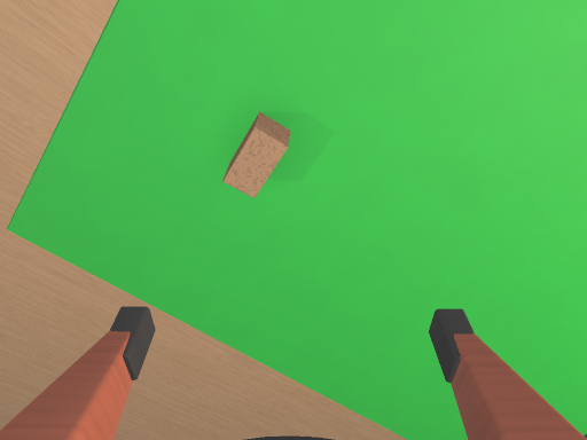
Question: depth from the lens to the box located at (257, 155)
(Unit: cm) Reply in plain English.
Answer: The distance from the camera to the box located at (257, 155) is 37.3 centimetres.

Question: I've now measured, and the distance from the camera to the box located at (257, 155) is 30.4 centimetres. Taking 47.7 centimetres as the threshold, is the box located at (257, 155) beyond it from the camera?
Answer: no

